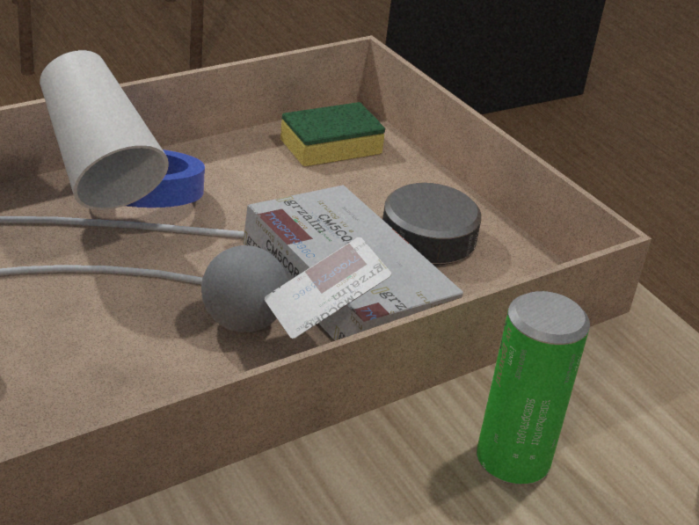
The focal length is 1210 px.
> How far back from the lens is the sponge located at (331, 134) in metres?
around 1.141 m
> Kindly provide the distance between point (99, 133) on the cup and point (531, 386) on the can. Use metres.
around 0.391 m
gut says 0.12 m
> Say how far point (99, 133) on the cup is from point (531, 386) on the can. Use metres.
around 0.391 m
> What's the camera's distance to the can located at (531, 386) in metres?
around 0.779 m
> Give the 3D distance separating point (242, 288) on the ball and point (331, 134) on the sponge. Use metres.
around 0.293 m
